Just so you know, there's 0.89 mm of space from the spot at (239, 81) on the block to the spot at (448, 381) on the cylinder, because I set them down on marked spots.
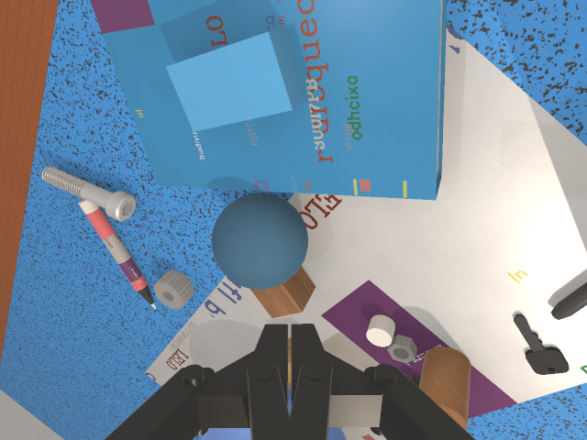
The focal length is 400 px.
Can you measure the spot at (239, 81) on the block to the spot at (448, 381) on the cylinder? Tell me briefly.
I think there's been a mix-up: it looks like 242 mm, not 0.89 mm.
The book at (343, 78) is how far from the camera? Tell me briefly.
Approximately 200 mm.
